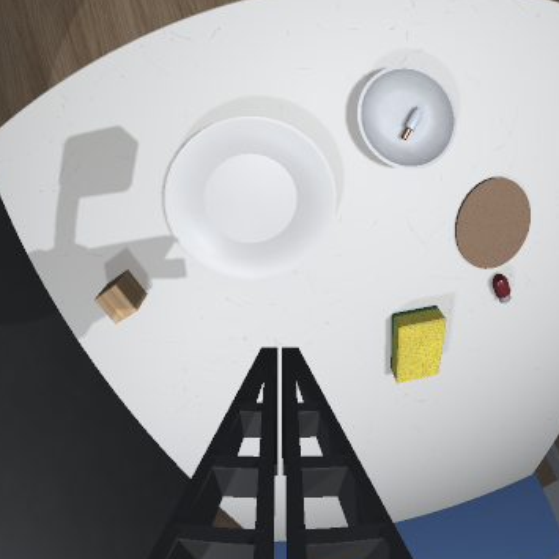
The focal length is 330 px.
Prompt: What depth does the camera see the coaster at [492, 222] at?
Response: Approx. 287 millimeters

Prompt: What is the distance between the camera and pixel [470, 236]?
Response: Approx. 296 millimeters

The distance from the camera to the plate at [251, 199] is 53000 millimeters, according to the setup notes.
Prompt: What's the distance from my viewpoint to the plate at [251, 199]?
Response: That 53000 millimeters doesn't fit this picture. I'd estimate 279 millimeters.

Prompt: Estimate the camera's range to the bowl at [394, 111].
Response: Approx. 242 millimeters

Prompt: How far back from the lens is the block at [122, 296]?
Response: Approx. 287 millimeters

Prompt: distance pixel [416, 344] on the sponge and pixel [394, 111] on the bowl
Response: Approx. 237 millimeters

